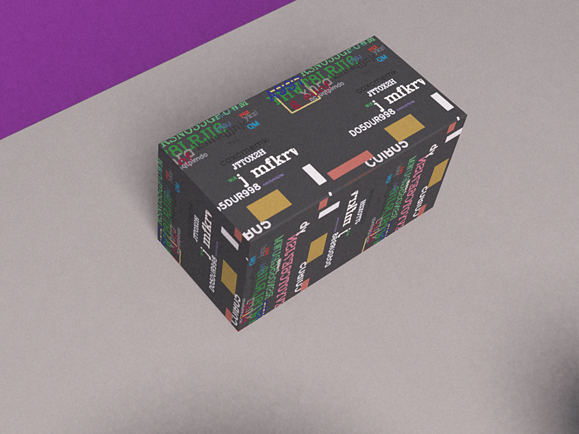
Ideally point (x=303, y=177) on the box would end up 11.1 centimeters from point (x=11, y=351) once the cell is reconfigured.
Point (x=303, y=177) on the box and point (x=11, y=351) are 15 centimeters apart.
